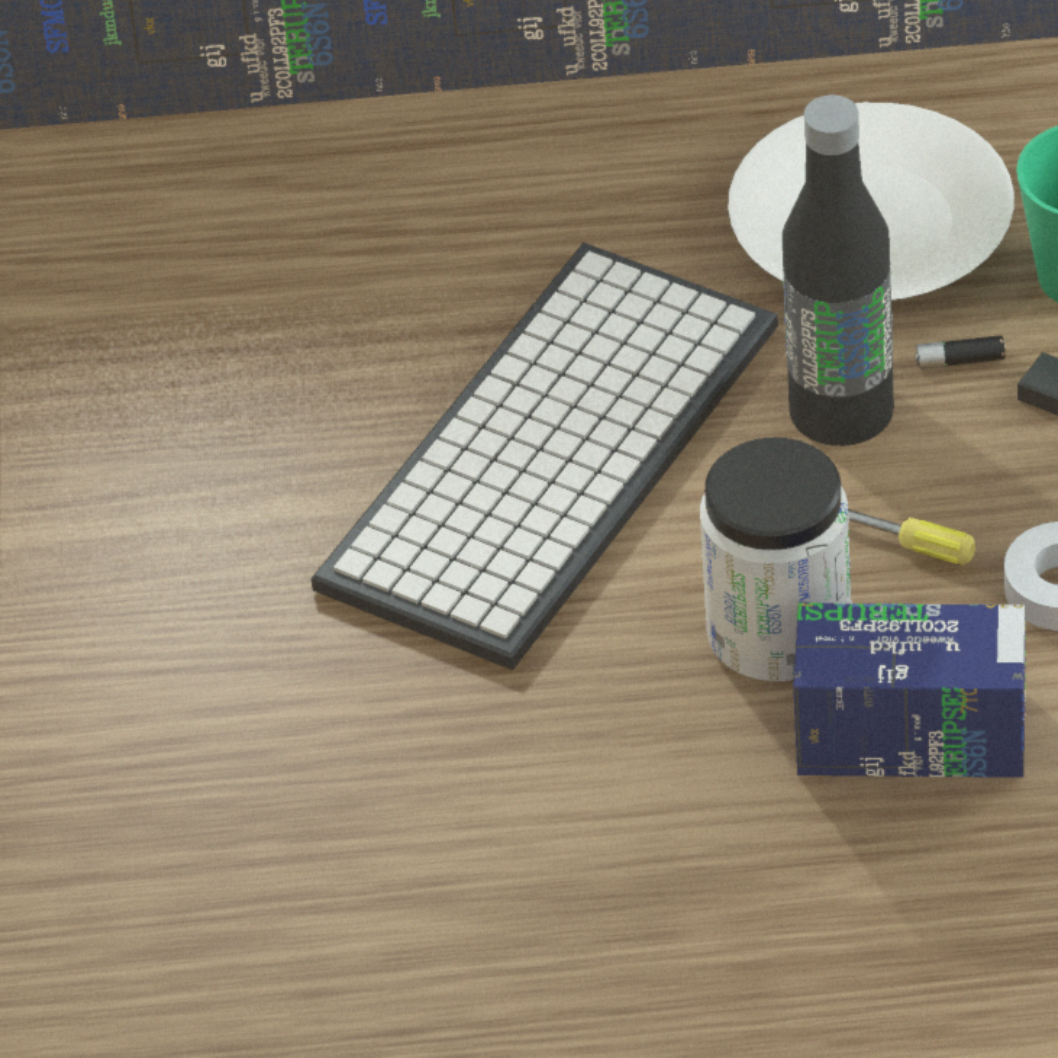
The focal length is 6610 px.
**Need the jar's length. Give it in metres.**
roughly 0.14 m

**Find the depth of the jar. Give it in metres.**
roughly 3.56 m

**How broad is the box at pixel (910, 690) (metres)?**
roughly 0.12 m

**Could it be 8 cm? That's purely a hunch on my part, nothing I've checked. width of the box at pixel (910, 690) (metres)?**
roughly 0.12 m

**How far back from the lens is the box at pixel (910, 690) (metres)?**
roughly 3.53 m

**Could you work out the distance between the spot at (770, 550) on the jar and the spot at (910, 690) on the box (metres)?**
roughly 0.11 m

